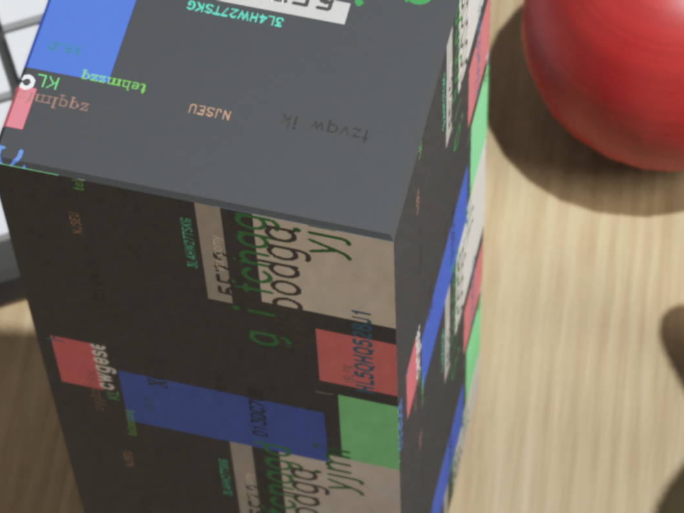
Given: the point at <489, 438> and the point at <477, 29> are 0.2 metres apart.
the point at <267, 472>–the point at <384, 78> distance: 0.126 metres
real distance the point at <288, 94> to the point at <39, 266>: 0.068 metres
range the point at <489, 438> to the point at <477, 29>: 0.2 metres
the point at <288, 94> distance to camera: 0.542 metres
